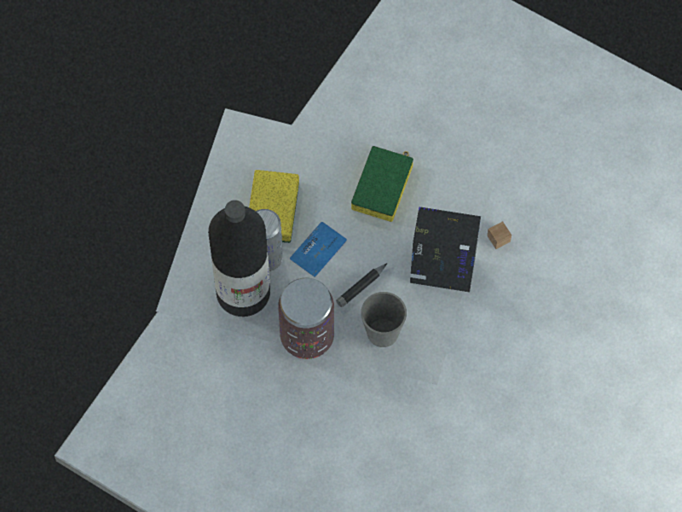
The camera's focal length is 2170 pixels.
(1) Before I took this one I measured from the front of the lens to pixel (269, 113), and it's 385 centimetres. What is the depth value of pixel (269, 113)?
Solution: 385 centimetres
